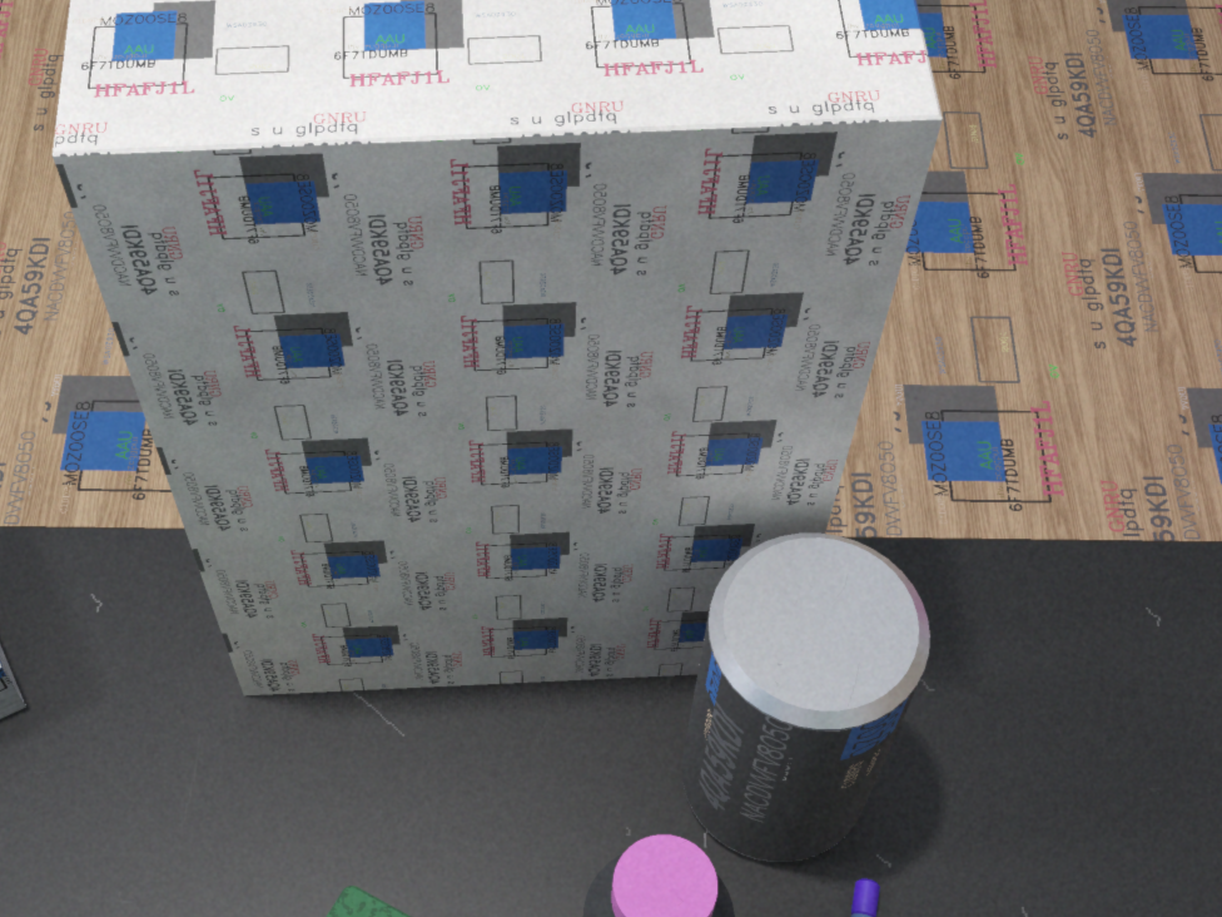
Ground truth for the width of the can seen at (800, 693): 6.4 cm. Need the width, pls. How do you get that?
Physical size: about 6.4 cm (as stated)
No estimate is needed, so the answer is 6.4 cm.
